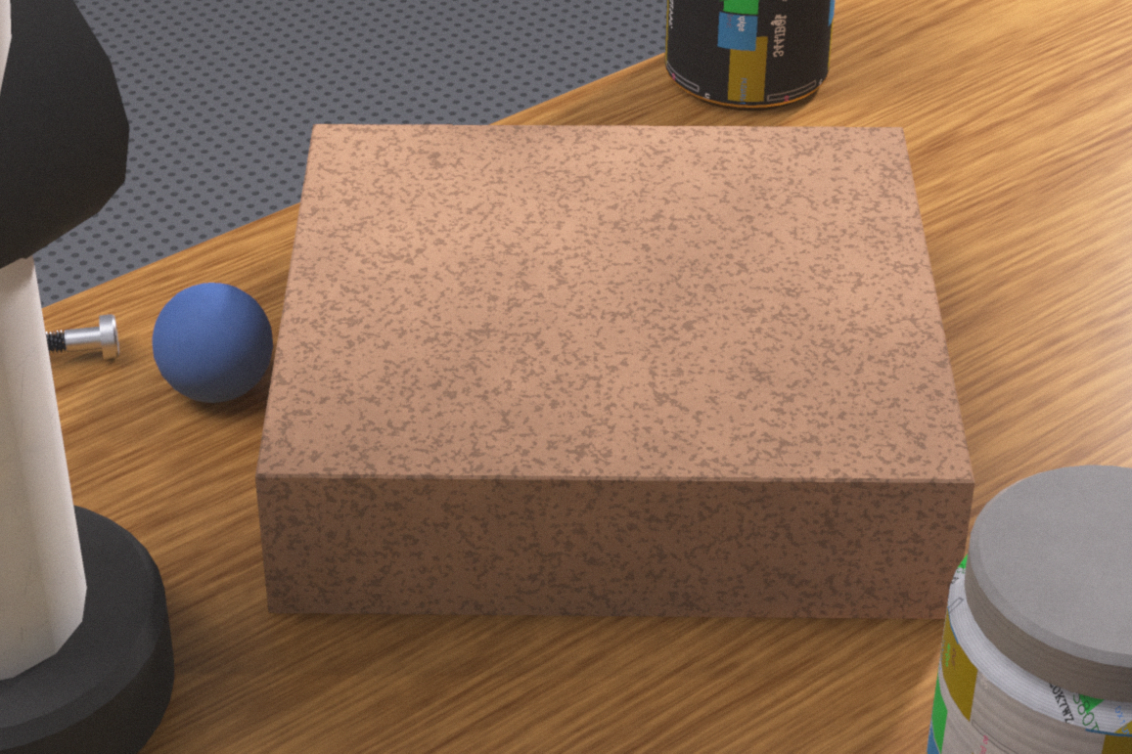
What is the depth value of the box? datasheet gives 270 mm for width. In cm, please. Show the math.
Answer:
True size ≈ 27.0 cm (your figure)
Endpoints: (273, 367), (952, 373)
Size in the image = √((952 − 273)² + (373 − 367)²) = 679 px
Focal length ≈ 2370 px
Depth = focal length × true size ÷ size in the image = 2370 × 27.0 ÷ 679 = 94.2 cm
